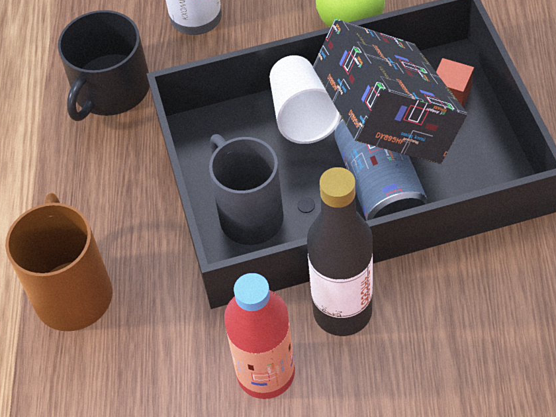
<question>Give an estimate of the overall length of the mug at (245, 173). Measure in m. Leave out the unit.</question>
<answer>0.116</answer>
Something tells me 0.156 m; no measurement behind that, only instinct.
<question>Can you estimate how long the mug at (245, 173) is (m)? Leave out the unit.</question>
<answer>0.116</answer>
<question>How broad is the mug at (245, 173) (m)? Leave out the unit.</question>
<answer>0.066</answer>
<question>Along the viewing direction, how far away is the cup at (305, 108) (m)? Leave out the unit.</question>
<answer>1.287</answer>
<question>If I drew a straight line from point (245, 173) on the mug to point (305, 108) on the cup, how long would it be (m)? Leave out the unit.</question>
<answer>0.113</answer>
